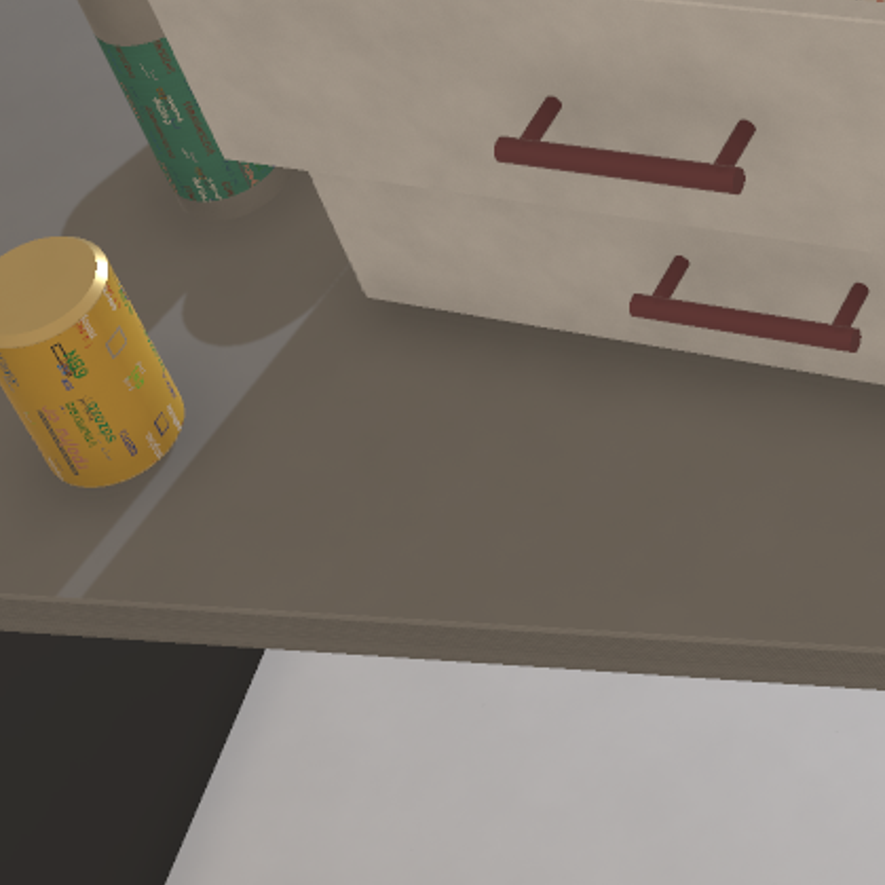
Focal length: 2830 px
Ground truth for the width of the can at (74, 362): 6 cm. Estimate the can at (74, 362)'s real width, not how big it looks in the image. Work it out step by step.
True span ≈ 6.0 cm (as stated)
Answer: 6.0 cm
